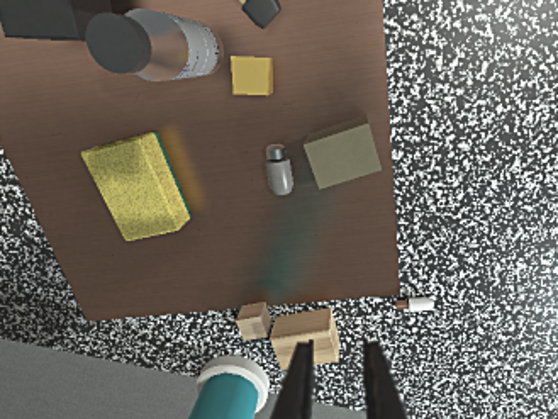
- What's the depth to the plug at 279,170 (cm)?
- 36.4 cm
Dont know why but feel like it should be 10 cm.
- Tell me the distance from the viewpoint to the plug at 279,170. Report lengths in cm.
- 36.4 cm
